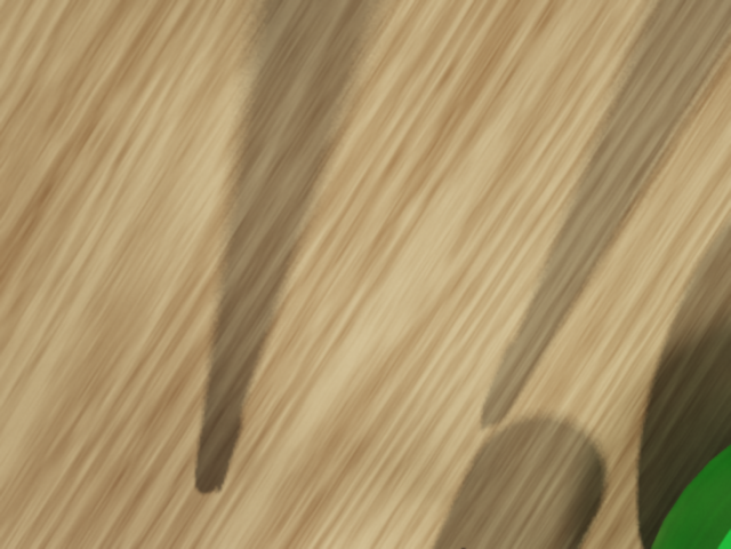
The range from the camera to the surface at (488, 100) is 151 mm.
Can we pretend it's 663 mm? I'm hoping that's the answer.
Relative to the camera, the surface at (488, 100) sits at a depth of 151 mm.
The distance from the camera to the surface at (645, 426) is 169 mm.
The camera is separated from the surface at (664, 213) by 162 mm.
